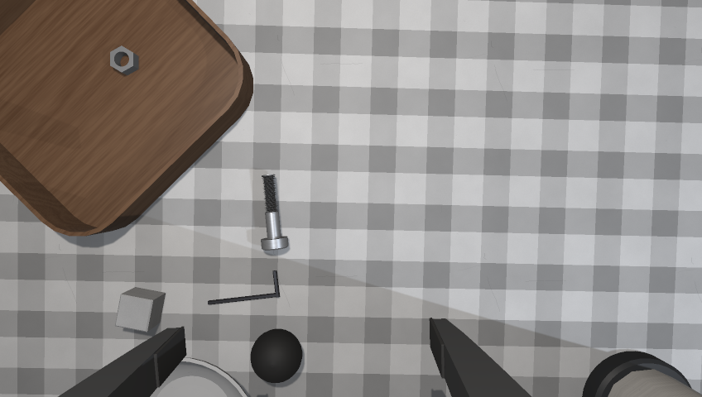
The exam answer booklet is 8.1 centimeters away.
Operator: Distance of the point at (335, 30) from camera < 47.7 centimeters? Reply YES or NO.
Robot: YES
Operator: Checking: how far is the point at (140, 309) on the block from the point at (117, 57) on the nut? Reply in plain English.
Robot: Estimated: 21.2 centimeters.
